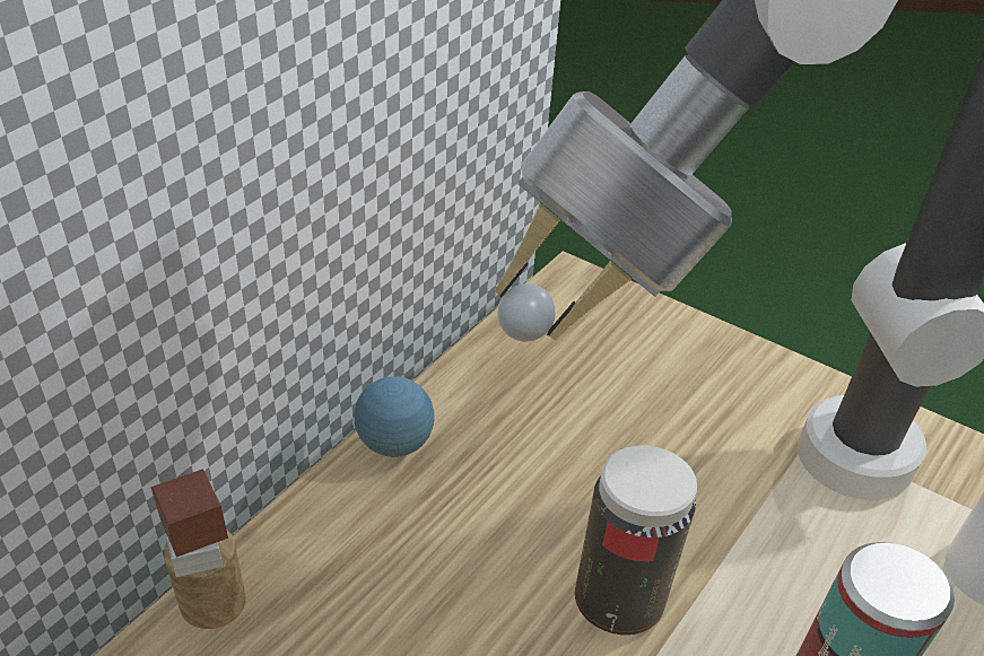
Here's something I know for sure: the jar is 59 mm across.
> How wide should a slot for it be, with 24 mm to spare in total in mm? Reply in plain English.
That would be 83 mm.
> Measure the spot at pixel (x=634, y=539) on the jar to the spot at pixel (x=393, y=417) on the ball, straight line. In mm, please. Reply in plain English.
Straight line: 227 mm.
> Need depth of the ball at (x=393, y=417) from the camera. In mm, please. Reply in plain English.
The depth is 768 mm.
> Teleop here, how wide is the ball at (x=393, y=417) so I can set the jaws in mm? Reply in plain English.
61 mm
